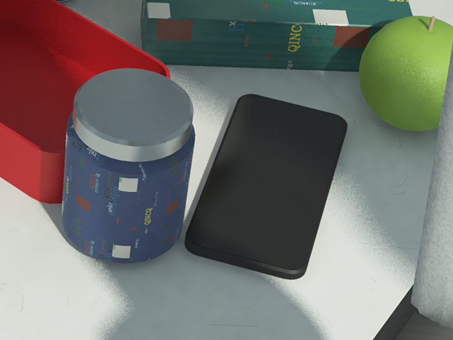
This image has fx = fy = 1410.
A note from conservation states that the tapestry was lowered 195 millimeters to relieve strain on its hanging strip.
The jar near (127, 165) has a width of 71 millimeters.
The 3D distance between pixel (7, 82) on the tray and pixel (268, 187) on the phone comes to 192 millimeters.
